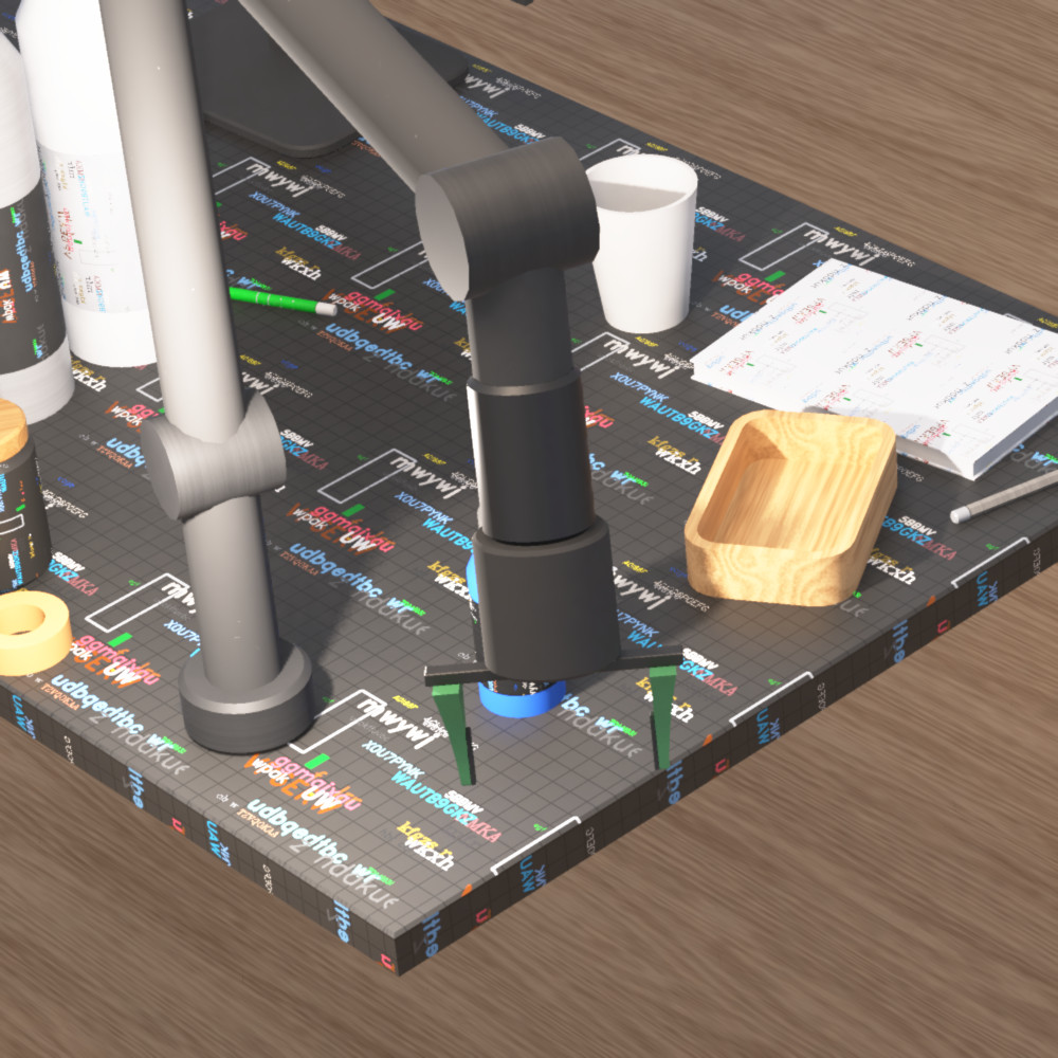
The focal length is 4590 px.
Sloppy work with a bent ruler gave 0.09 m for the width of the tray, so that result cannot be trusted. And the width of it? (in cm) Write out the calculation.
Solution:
Distance from the camera ≈ 270.3 cm
Edge pixels: (697, 498), (884, 516)
Size in the image = √((884 − 697)² + (516 − 498)²) = 188 px
True size = distance from the camera × size in the image ÷ focal length = 270.3 × 188 ÷ 4590 = 11.1 cm
